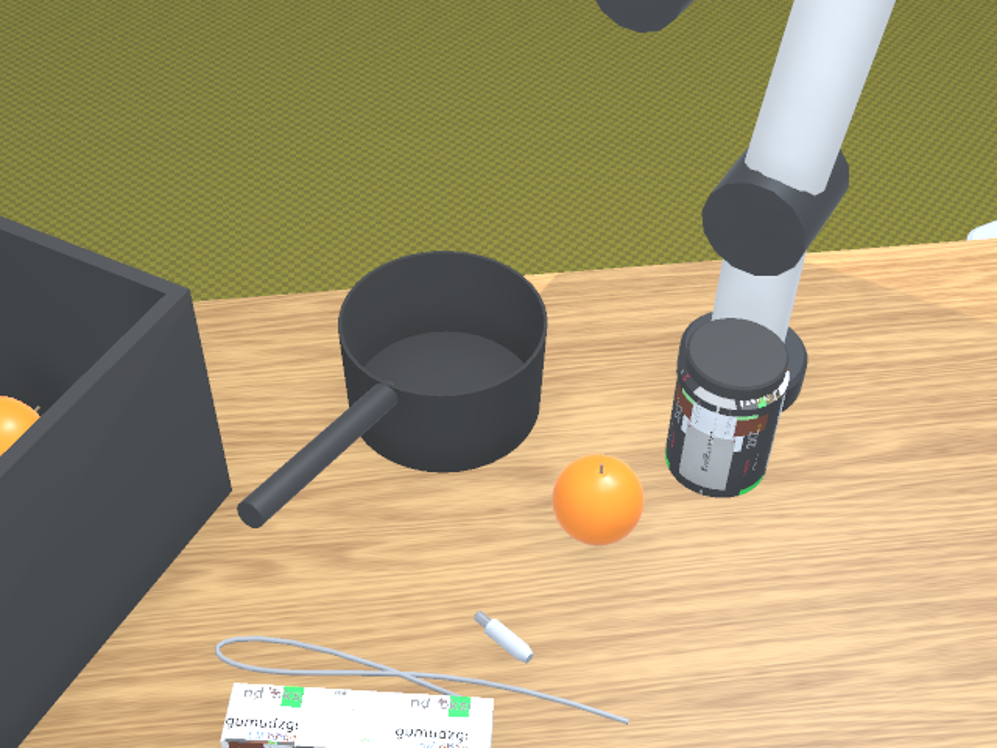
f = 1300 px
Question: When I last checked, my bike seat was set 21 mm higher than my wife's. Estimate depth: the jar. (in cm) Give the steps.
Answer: Actual size: about 8.1 cm
Edges: (673, 399), (779, 416)
Size in pixels = sqrt((779 - 673)^2 + (416 - 399)^2) = 107 px
Depth = focal length * actual size / size in pixels = 1300 * 8.1 / 107 = 98.4 cm
